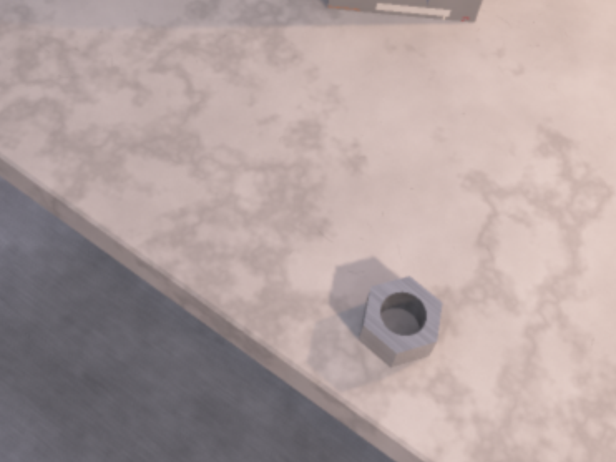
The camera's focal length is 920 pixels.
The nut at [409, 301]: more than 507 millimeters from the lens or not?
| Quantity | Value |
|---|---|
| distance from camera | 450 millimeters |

no

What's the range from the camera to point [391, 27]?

roughly 549 millimeters

